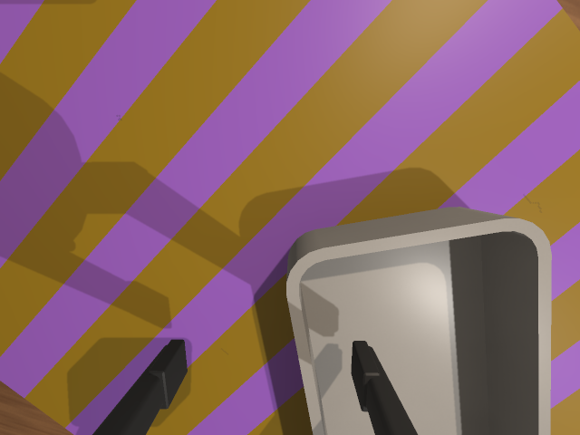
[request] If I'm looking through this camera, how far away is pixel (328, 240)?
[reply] 3.3 inches
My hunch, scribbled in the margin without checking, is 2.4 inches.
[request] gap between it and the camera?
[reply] 3.3 inches
